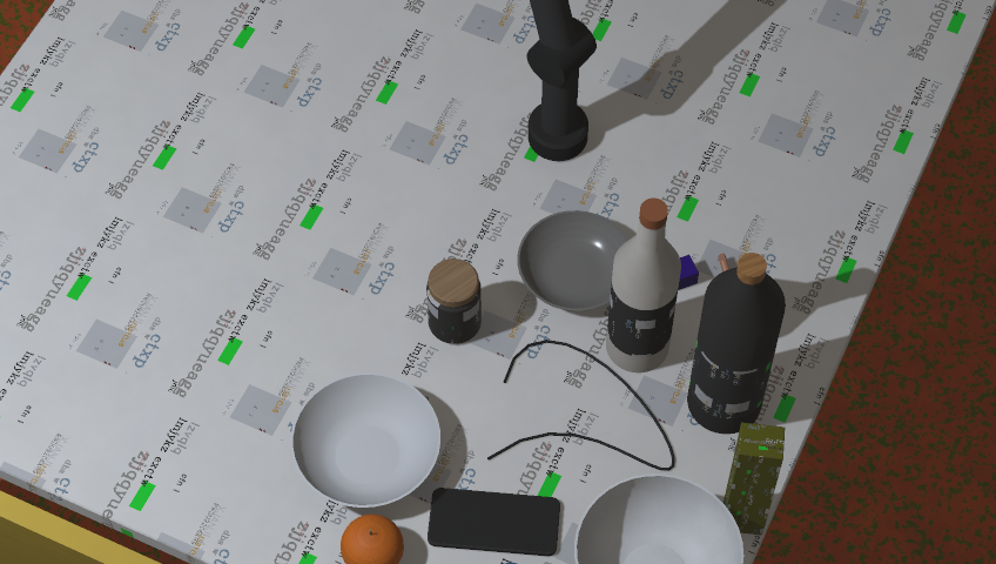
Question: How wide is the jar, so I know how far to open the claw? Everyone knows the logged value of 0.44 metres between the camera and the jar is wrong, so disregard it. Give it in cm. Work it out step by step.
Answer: Distance ≈ 243.1 cm
Edge pixels: (428, 301), (480, 301)
Span in pixels = 480 - 428 = 52 px
Focal length ≈ 2090 px
Actual span = distance × span in pixels / focal length = 243.1 × 52 / 2090 = 6.0 cm
